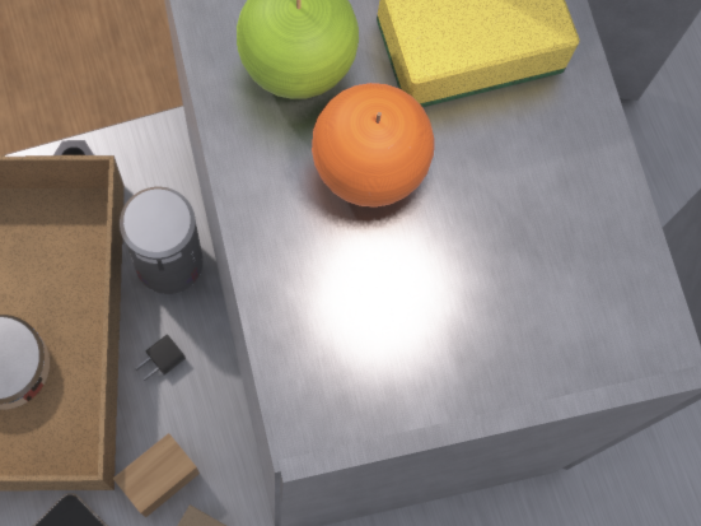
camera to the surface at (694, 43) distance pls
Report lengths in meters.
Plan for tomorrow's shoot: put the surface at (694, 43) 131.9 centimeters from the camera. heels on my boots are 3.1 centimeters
1.217
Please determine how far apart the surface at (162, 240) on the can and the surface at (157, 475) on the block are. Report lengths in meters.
0.209
